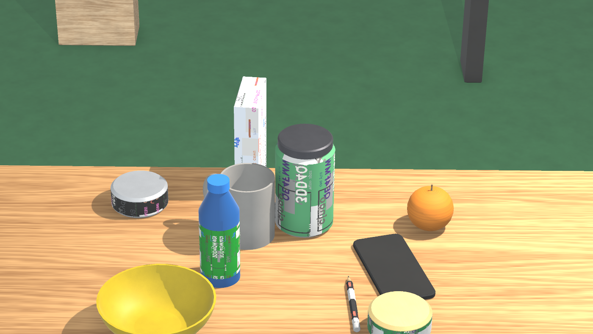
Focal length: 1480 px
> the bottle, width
0.05 m
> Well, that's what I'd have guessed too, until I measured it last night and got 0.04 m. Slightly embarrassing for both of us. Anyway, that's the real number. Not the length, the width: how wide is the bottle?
0.04 m
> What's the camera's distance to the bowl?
1.47 m
